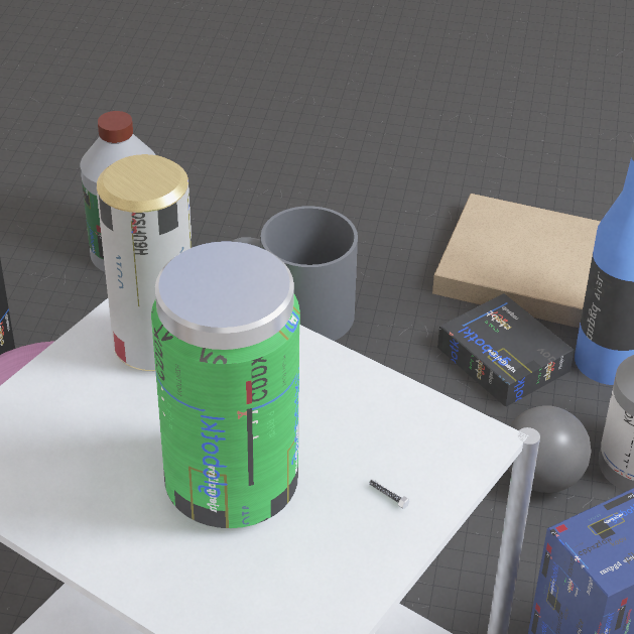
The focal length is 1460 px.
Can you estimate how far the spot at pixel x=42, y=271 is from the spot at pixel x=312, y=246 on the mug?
About 0.253 m
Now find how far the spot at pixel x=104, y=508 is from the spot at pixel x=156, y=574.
About 0.056 m
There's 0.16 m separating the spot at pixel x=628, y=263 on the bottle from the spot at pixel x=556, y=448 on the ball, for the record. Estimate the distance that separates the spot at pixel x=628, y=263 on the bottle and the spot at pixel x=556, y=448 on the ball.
0.16 m
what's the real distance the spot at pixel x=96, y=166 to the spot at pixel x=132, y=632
About 0.426 m
